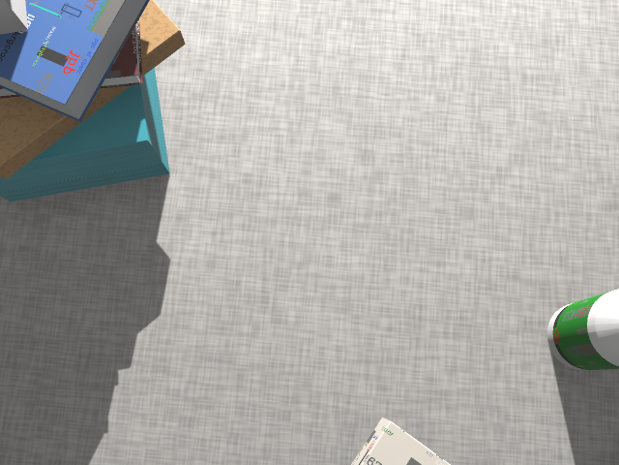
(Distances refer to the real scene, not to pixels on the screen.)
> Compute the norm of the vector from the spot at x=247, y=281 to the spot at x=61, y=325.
Approximately 17.7 centimeters.
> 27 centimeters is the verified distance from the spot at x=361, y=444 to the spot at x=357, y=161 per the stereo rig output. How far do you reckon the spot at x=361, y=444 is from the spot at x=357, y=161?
27 centimeters.
